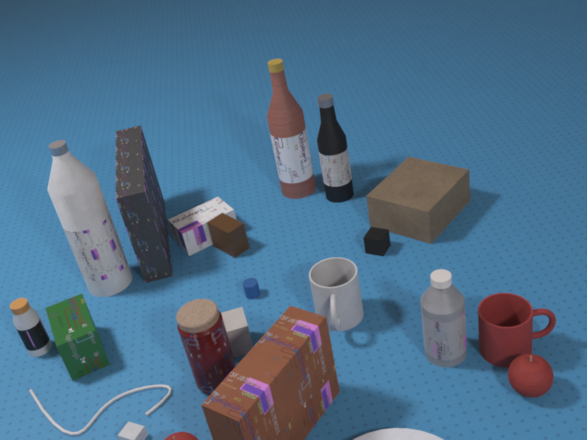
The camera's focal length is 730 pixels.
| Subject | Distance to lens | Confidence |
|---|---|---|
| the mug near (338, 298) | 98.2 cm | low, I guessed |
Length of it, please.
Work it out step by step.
Depth ≈ 122.8 cm
Endpoints: (330, 257), (342, 330)
Apparent size = √((342 - 330)² + (330 - 257)²) = 74 px
True size = depth · apparent size / focal length = 122.8 · 74 / 730 = 12.4 cm
